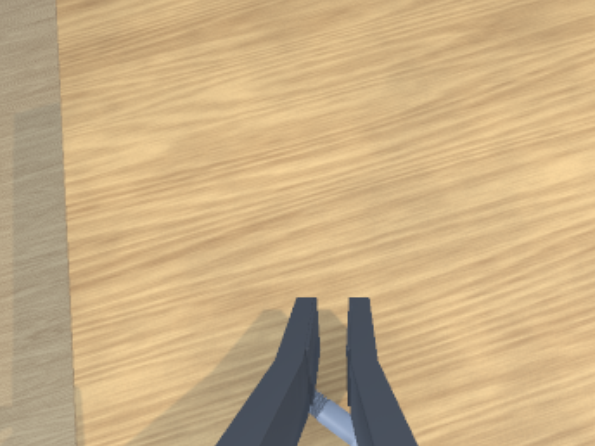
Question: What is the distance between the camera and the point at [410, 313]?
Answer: 149 mm, roughly.

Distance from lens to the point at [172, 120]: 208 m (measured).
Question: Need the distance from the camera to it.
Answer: 208 m can't be right. It looks like about 208 mm.

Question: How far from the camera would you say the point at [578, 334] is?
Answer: Close to 134 mm.

